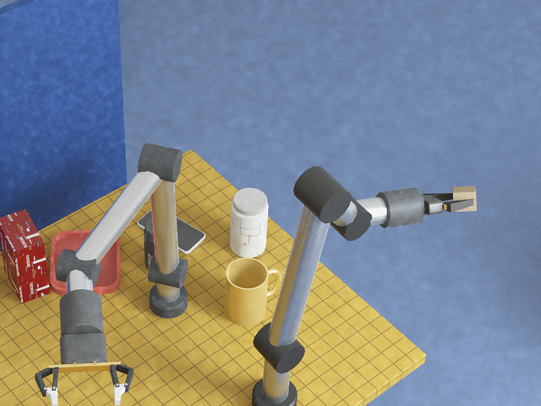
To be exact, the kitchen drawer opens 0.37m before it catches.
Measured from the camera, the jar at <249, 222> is 2.58m away.
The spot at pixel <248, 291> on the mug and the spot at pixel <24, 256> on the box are 0.44m apart.
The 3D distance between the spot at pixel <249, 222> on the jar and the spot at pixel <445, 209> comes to 0.46m.
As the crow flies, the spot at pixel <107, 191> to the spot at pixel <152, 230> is 0.73m.
